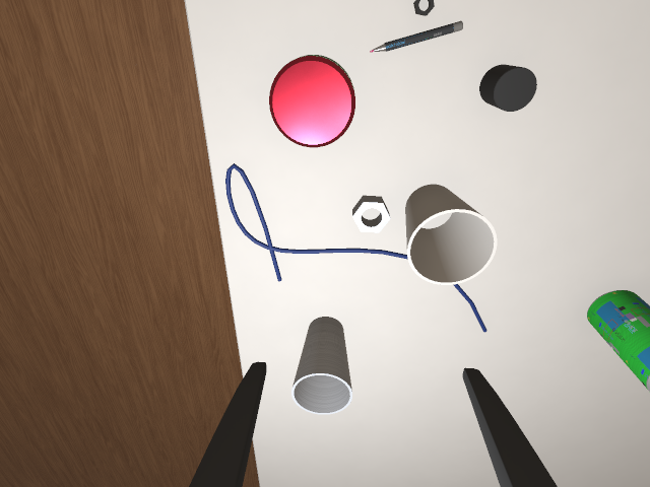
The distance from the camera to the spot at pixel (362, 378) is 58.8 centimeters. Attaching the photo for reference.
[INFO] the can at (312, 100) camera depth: 35.4 centimeters.
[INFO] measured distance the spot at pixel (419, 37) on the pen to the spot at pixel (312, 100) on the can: 11.8 centimeters.
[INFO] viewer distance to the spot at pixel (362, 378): 58.8 centimeters.
